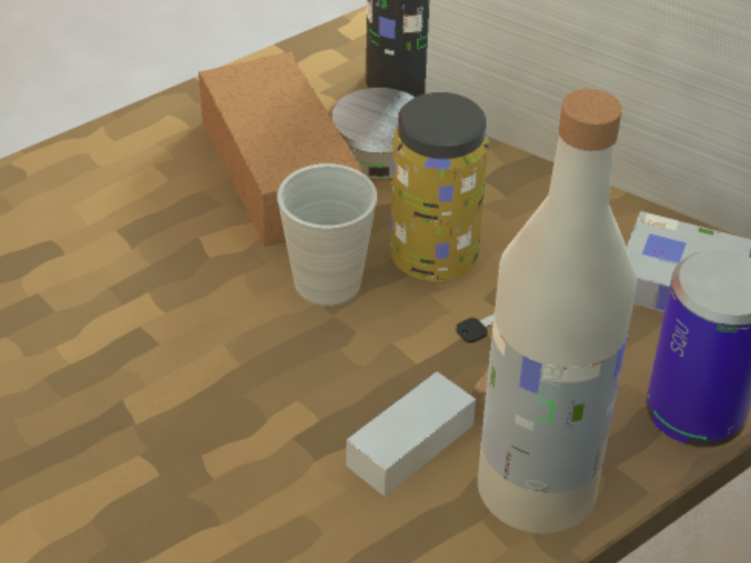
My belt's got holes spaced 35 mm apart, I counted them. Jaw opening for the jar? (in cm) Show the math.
Distance: about 100.8 cm
Edges: (393, 182), (483, 190)
Span in pixels = sqrt((483 - 393)^2 + (190 - 182)^2) = 90 px
Focal length: about 1440 px
Real span = distance * span in pixels / focal length = 100.8 * 90 / 1440 = 6.3 cm
